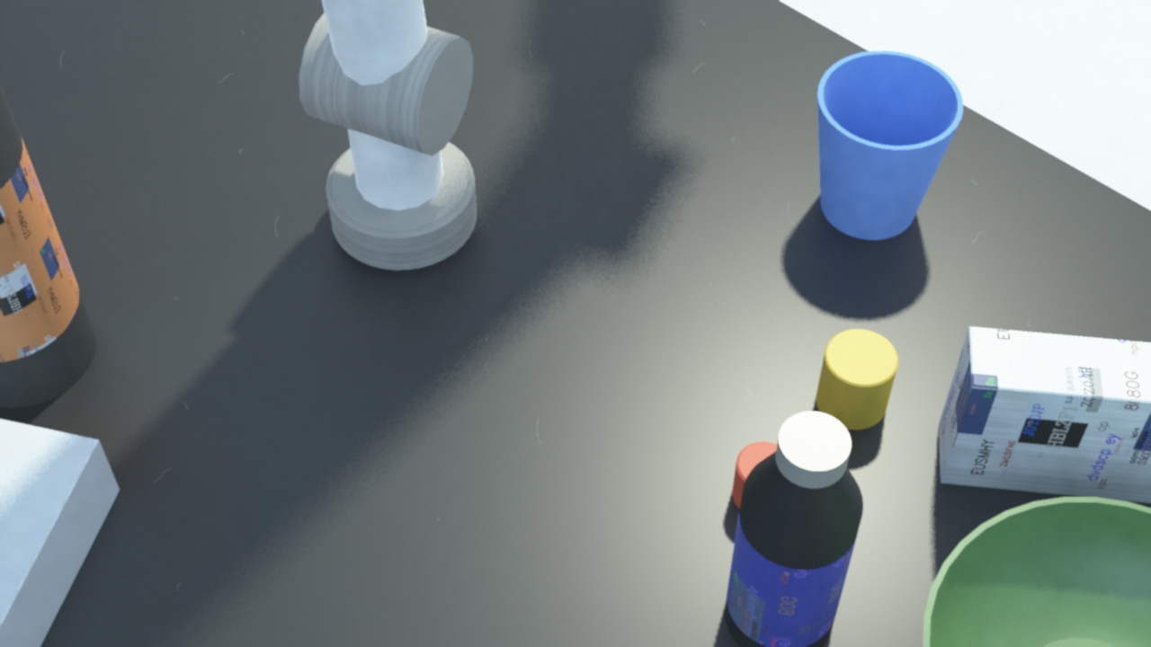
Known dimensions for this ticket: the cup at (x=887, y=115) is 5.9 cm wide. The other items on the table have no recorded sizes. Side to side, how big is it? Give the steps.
Actual size = 5.9 cm (as stated)
There's nothing to calculate: the width is 5.9 cm.
